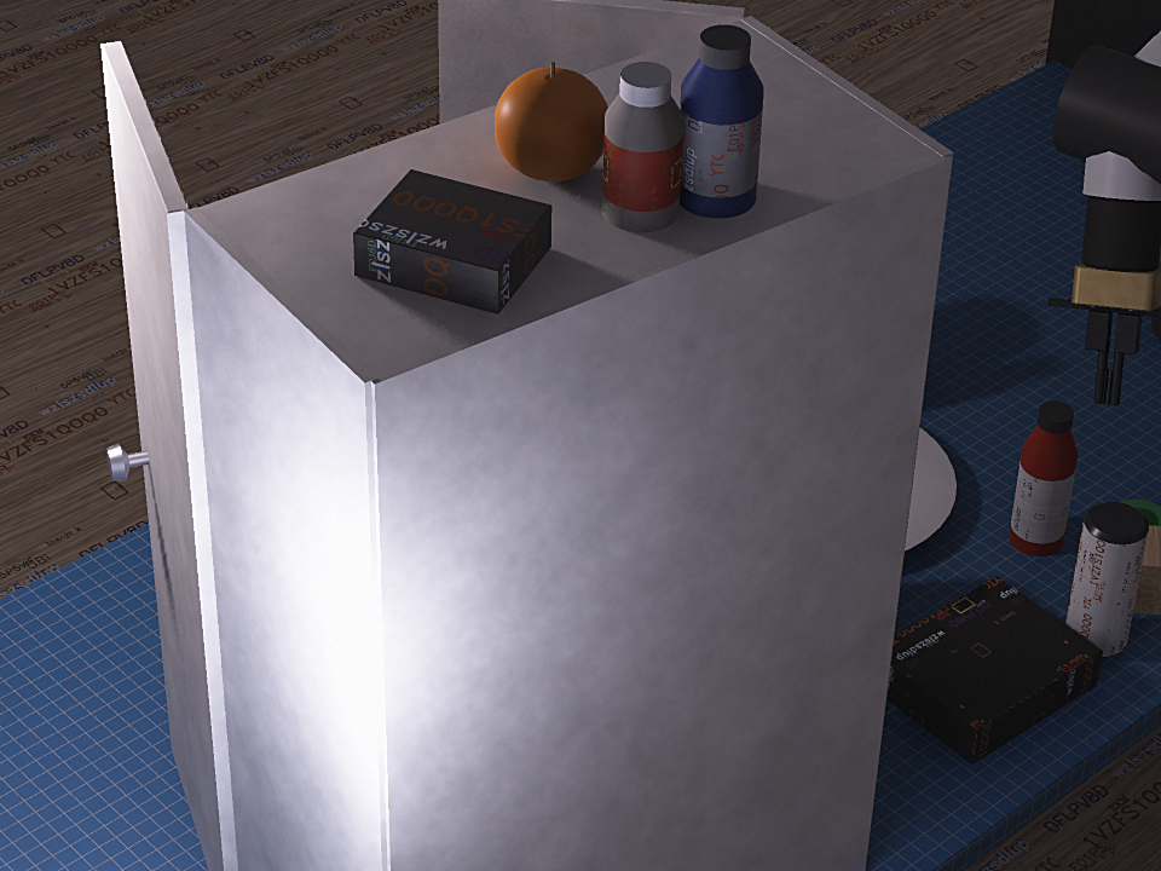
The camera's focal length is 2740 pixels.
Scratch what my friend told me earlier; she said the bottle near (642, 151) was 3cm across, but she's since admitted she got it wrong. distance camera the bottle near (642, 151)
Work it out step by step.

Real span: about 4.6 cm
Opposite edges: (603, 145), (681, 148)
Span in the image = sqrt((681 - 603)^2 + (148 - 145)^2) = 78 px
Distance from the camera = focal length * real span / span in the image = 2740 * 4.6 / 78 = 161.6 cm
